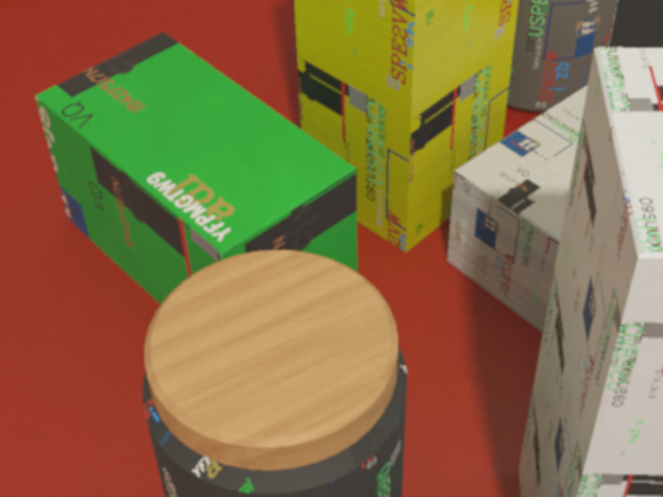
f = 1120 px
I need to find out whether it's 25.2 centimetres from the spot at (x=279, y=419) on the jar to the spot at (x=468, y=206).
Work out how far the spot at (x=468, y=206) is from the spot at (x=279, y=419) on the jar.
About 19.4 centimetres
